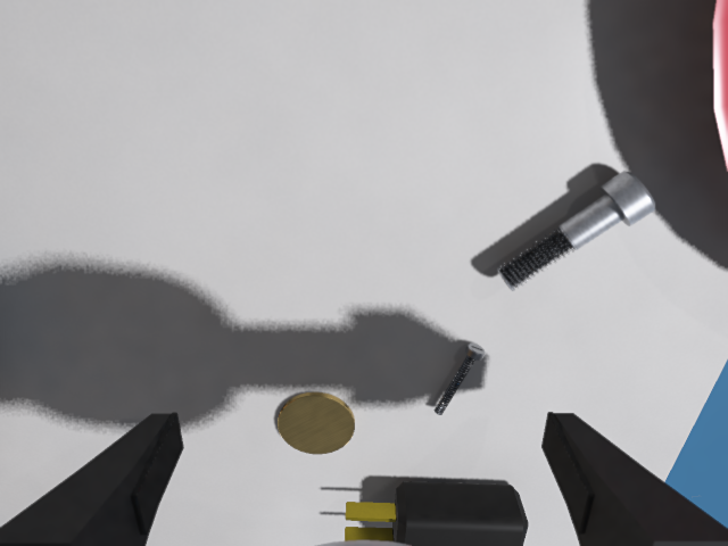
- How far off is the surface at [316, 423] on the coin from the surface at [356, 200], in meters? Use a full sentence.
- The direct distance between the surface at [316, 423] on the coin and the surface at [356, 200] works out to 0.076 m.
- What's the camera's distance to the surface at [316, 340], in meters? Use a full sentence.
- The camera sees the surface at [316, 340] at a depth of 0.156 m.
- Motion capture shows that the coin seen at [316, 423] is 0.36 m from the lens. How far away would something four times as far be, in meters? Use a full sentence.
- Going by the figure you gave, it's 1.44 m.
